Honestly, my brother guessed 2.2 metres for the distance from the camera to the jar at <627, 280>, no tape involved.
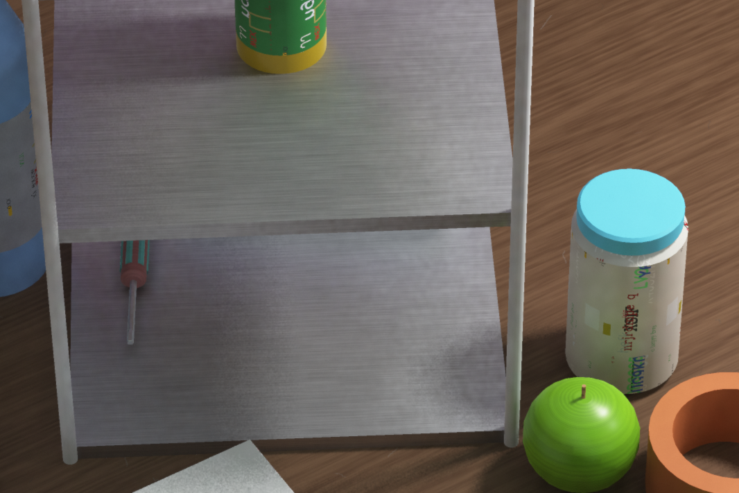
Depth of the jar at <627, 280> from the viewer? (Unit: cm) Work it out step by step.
Real span: about 14.5 cm
Opposite edges: (617, 388), (634, 169)
Span in the image = sqrt((634 - 617)^2 + (388 - 169)^2) = 220 px
Focal length: about 3660 px
Depth = focal length * real span / span in the image = 3660 * 14.5 / 220 = 241.2 cm
